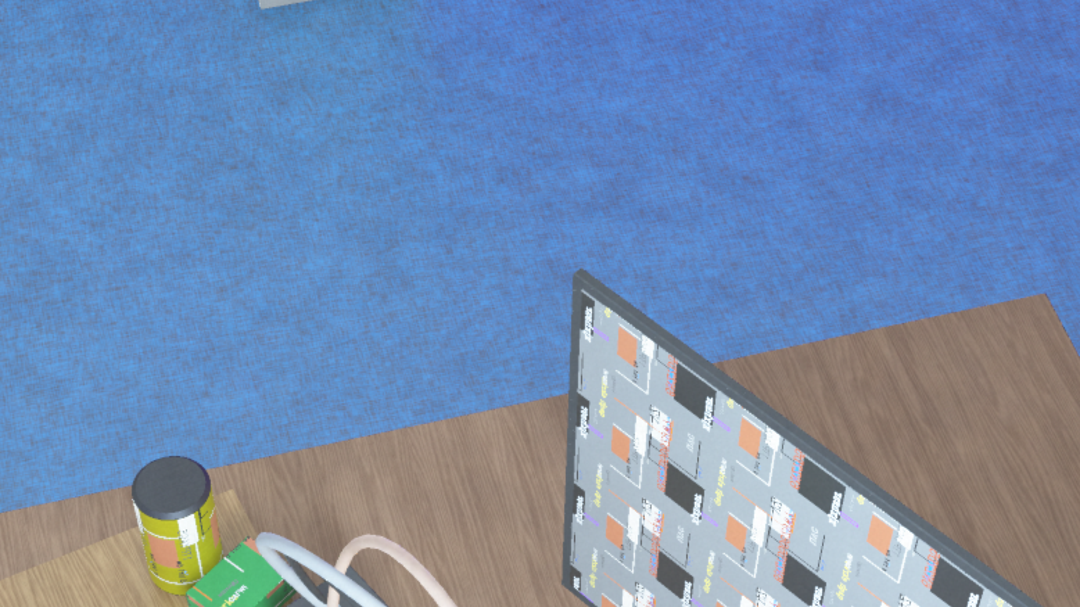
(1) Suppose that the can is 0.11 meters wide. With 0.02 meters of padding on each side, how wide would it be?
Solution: 0.15 meters.
